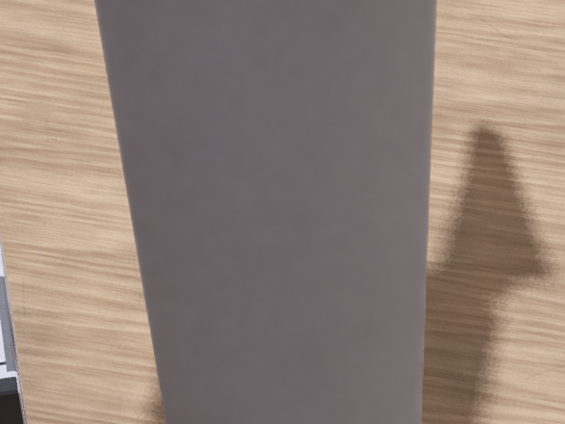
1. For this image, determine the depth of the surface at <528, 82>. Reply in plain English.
Roughly 86 cm from the viewpoint.
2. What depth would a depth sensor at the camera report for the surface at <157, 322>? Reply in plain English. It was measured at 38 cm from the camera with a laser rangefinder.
No need to estimate: it's 38 cm.
